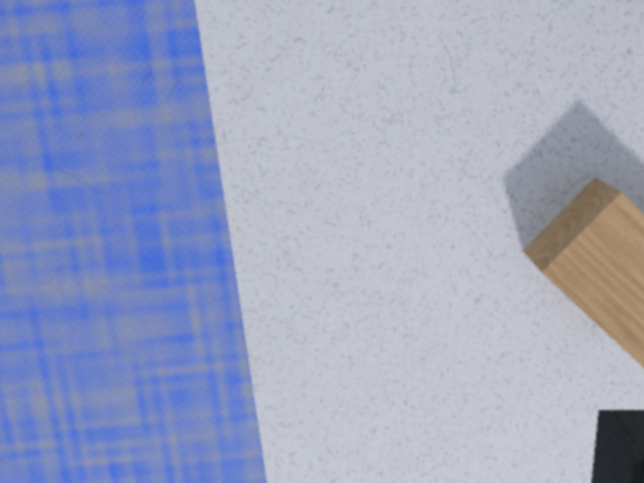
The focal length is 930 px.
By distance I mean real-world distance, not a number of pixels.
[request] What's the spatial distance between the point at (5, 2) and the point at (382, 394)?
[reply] Approximately 0.153 m.
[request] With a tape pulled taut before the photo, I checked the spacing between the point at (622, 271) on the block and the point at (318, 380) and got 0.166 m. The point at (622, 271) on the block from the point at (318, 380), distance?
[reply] You said it's 0.166 m.
